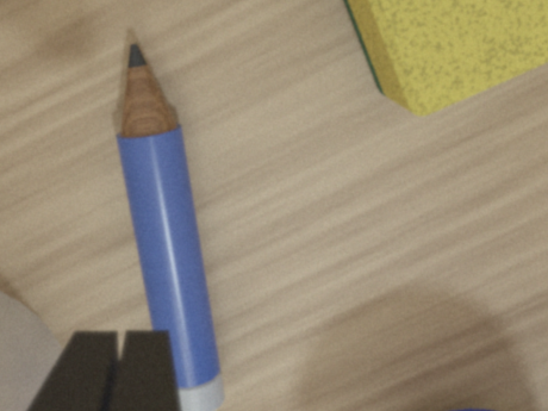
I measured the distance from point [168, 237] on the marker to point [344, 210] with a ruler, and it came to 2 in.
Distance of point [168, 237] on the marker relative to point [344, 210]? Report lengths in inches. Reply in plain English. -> 2 in, as you mentioned.
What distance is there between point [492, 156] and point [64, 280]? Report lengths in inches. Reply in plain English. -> It comes to 4.8 in.
